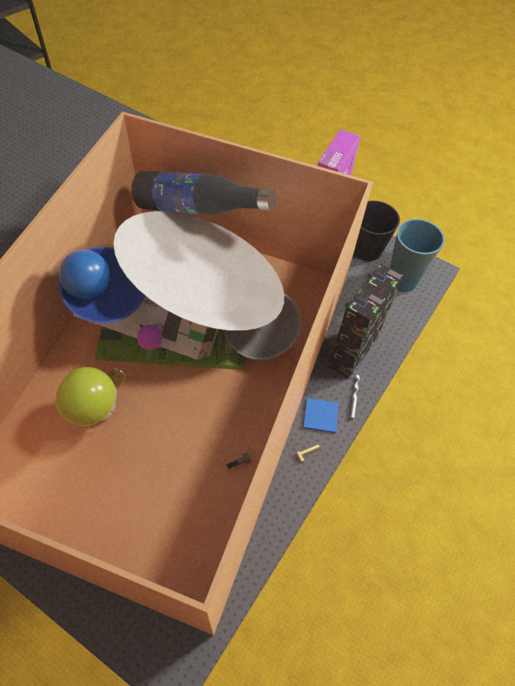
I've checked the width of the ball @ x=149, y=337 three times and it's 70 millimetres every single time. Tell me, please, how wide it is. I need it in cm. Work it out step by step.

Physical size = 7.0 cm (your figure)
There's nothing to calculate: the width is 7.0 cm.
